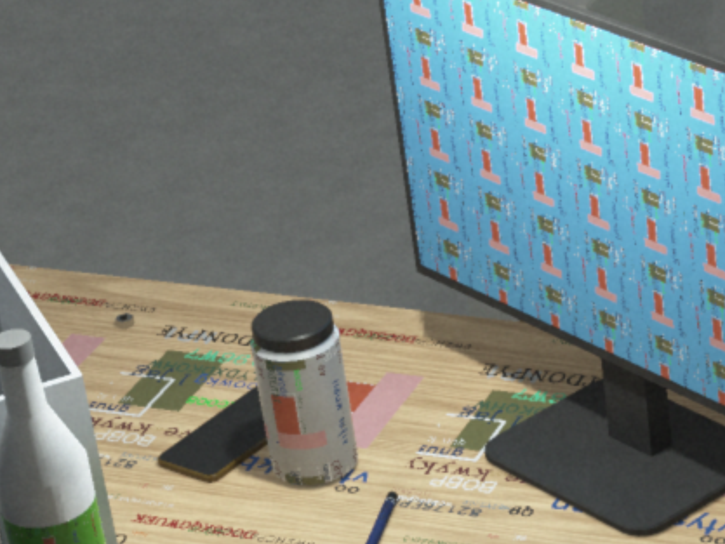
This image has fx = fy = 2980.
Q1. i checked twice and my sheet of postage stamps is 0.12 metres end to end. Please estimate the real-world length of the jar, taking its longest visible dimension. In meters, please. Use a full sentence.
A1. The true length of the jar, not its pixel size, is 0.17 metres.

